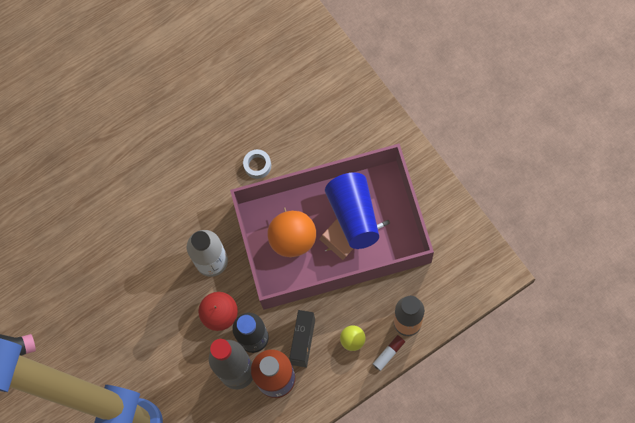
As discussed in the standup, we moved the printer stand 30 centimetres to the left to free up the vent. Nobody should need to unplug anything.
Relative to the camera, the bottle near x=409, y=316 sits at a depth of 182 centimetres.
